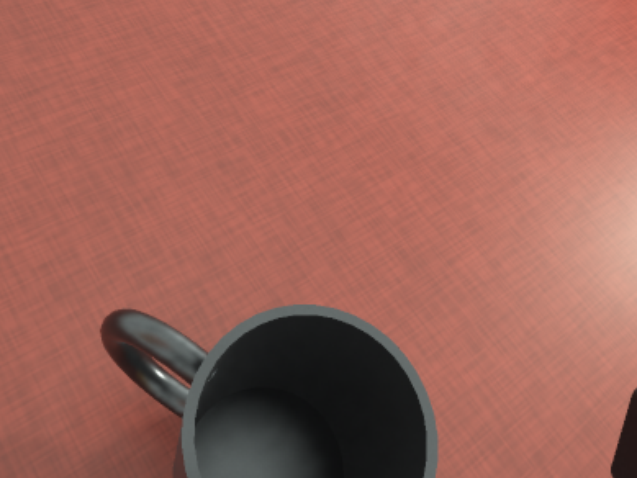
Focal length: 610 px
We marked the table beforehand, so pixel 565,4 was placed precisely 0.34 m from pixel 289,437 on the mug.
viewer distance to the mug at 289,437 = 0.24 m
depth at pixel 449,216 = 0.31 m
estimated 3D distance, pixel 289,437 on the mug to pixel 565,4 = 0.34 m
